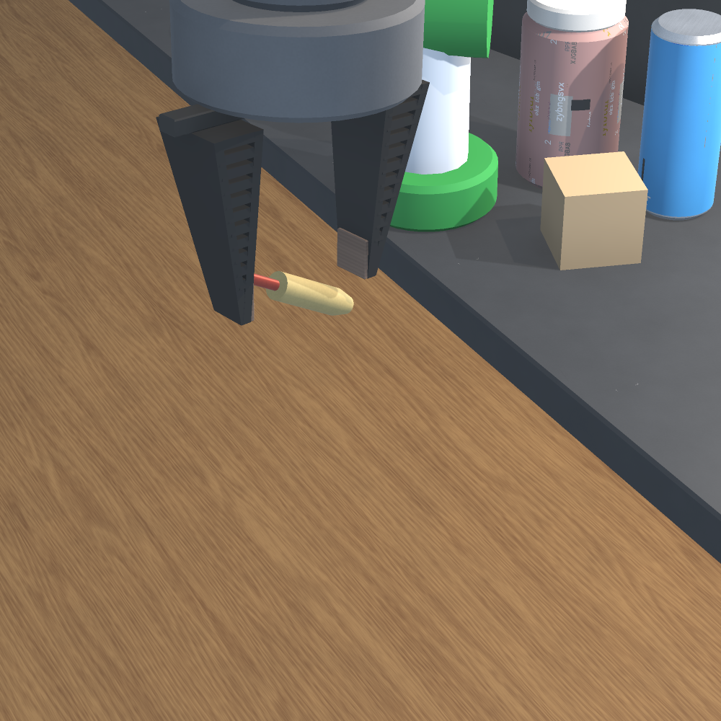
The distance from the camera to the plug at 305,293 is 58cm.
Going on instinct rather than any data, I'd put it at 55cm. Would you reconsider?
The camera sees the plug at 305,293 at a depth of 58cm.
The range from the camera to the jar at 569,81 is 109cm.
